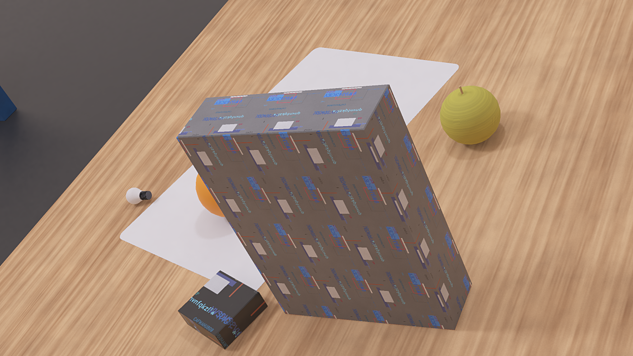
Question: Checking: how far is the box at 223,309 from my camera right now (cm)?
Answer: It's roughly 88.5 centimeters from the lens.

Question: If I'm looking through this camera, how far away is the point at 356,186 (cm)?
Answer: 69.3 centimeters, roughly.

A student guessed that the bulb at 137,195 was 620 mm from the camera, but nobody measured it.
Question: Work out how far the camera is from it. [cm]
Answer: It's 113.4 centimeters away.

